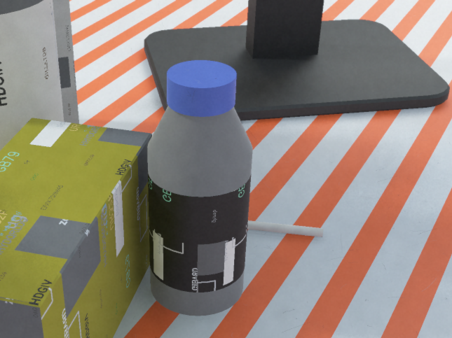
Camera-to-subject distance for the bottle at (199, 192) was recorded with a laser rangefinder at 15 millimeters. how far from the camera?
Roughly 332 millimeters. The 15 millimeters figure must have the wrong number or unit.
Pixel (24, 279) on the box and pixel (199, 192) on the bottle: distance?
Close to 93 millimeters.
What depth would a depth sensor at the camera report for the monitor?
Maybe 607 millimeters.
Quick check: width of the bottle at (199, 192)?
That'd be about 46 millimeters.
